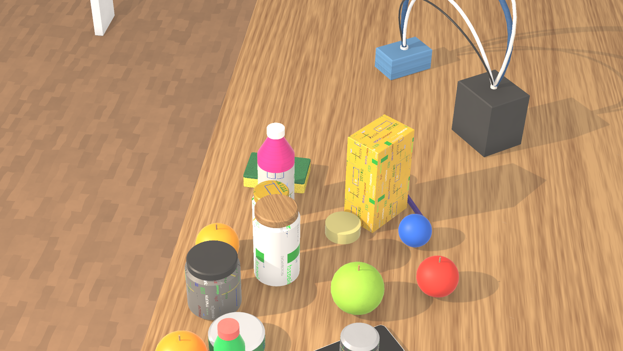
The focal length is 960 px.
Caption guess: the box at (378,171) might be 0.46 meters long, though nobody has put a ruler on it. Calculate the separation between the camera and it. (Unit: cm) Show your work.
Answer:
Real size ≈ 20.2 cm
Opposite edges: (371, 232), (383, 115)
Size in pixels = sqrt((383 - 371)^2 + (232 - 115)^2) = 118 px
Depth = focal length * real size / size in pixels = 960 * 20.2 / 118 = 164.3 cm
